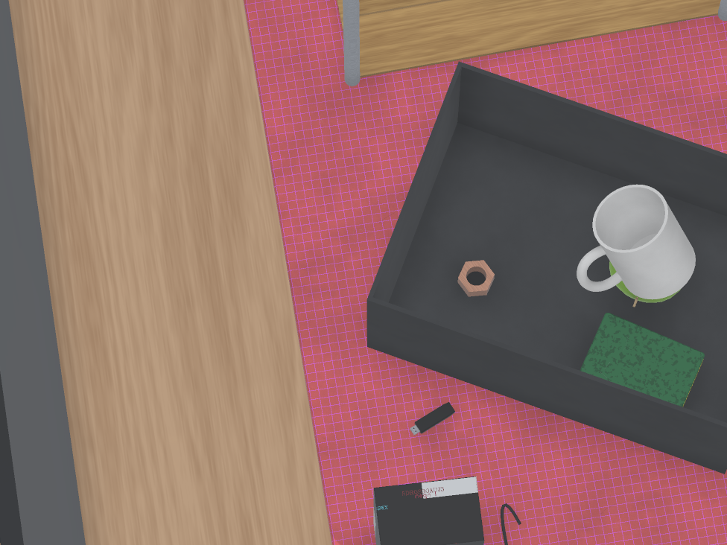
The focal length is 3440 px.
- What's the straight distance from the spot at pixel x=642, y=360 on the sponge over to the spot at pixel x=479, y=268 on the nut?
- That's roughly 0.19 meters.
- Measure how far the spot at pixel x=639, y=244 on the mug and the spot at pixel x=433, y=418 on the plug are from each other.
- The distance is about 0.27 meters.
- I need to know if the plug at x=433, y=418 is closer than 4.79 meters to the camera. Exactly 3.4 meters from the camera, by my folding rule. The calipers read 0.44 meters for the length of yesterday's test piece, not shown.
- Yes
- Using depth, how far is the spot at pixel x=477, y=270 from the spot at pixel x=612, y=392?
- 0.25 meters
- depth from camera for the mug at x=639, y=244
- Depth: 3.37 meters.
